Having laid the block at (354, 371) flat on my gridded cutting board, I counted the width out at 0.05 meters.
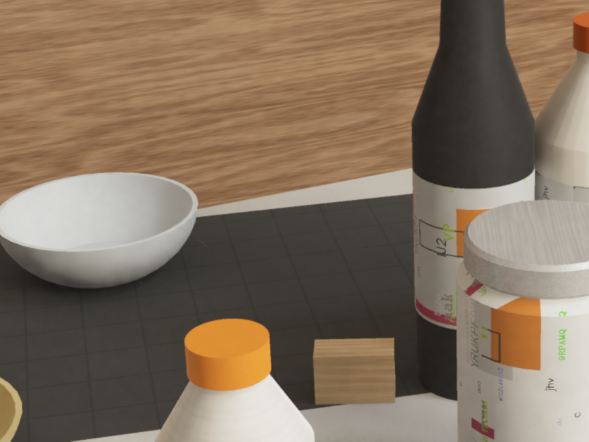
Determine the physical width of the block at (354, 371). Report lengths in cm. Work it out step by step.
True size = 5.0 cm (given)
No estimate is needed, so the answer is 5.0 cm.
